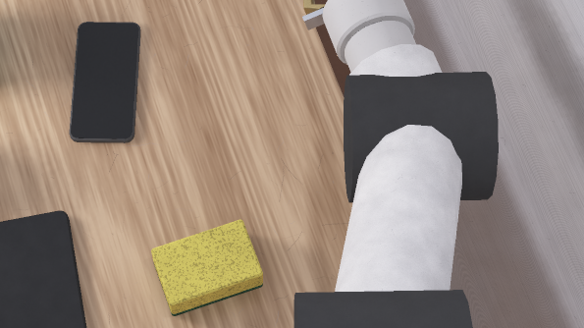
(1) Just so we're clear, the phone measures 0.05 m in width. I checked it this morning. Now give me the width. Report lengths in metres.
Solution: 0.05 m
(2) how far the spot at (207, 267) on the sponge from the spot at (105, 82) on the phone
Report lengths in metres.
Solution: 0.18 m
